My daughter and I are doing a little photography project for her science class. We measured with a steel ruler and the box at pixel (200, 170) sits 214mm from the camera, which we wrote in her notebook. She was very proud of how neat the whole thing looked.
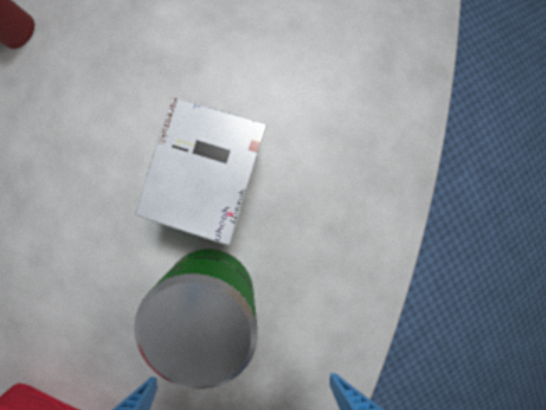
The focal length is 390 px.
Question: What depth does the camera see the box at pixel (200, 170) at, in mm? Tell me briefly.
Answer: The answer is 214mm.

